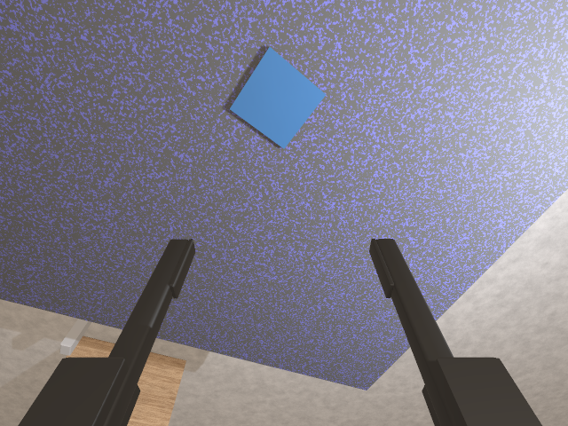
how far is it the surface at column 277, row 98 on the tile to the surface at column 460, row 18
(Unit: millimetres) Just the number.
246

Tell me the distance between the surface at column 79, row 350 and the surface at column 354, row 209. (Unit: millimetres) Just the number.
1829

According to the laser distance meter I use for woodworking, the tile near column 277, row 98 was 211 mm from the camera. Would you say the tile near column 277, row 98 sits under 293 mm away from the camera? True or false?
true

